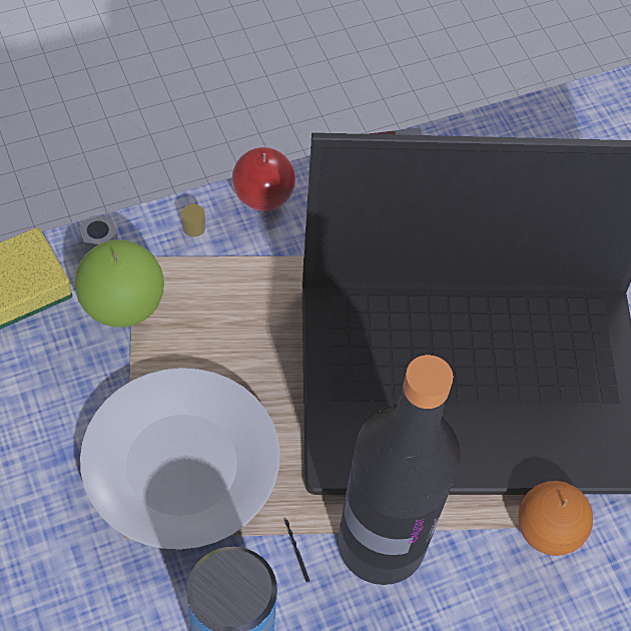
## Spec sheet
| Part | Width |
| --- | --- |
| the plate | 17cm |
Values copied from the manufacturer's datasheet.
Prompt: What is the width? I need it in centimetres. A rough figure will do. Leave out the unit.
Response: 17

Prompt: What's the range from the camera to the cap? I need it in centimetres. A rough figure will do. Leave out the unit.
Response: 117

